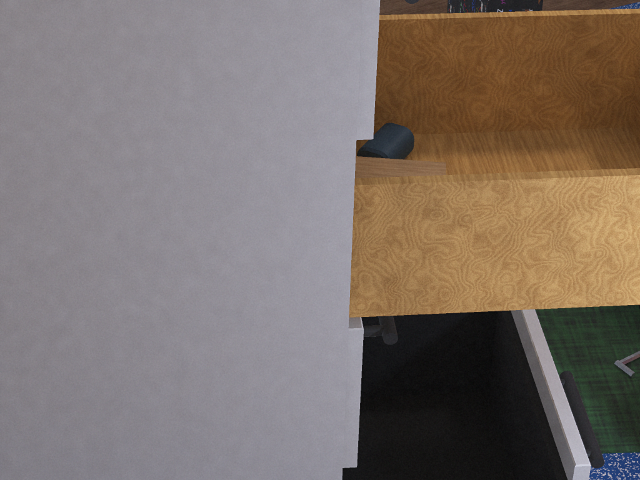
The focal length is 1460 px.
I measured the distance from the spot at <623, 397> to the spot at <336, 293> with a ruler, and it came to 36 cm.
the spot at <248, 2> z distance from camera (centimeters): 60.5
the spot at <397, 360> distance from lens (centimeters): 95.4
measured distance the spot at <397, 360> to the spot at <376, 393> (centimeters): 3
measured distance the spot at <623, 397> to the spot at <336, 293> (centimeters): 36
